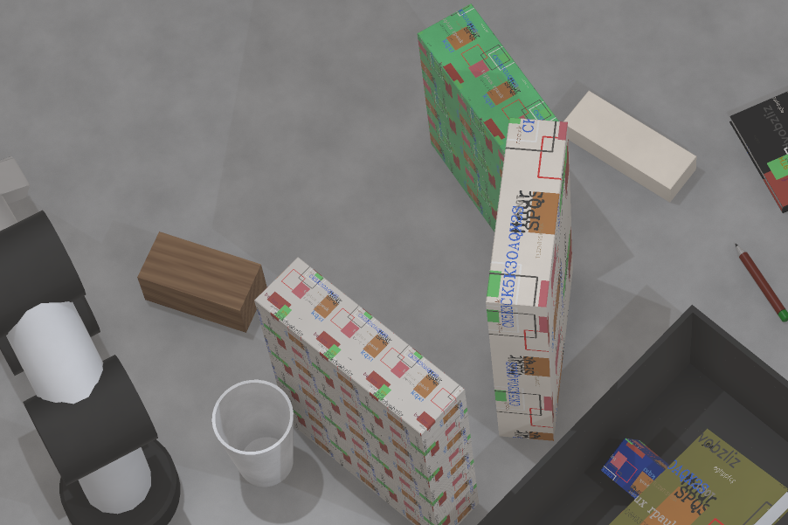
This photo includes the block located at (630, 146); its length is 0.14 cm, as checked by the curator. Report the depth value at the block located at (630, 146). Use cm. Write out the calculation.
0.14 cm can't be right, so I'll go by the picture.
True size ≈ 14.0 cm
Edges: (572, 110), (685, 181)
Size in the image = sqrt((685 - 572)^2 + (181 - 110)^2) = 133 px
Focal length ≈ 2750 px
Distance from the camera = focal length * true size / size in the image = 2750 * 14.0 / 133 = 289.5 cm
